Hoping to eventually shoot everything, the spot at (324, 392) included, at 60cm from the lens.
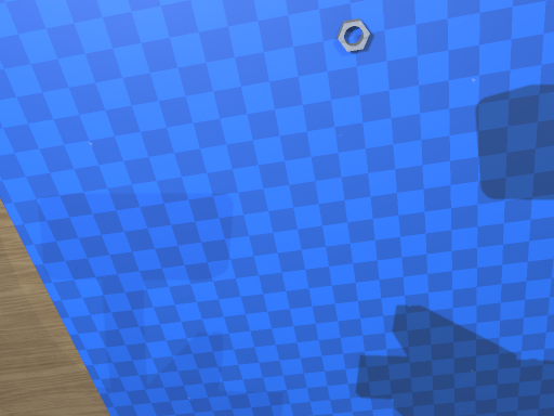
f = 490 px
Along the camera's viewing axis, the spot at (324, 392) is 26.4cm out.
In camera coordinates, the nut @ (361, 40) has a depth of 17.2cm.
